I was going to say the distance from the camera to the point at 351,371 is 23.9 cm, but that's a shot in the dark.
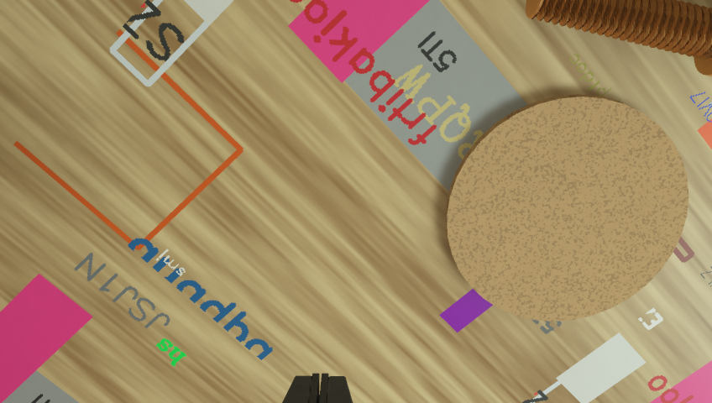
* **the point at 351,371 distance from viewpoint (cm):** 26.7
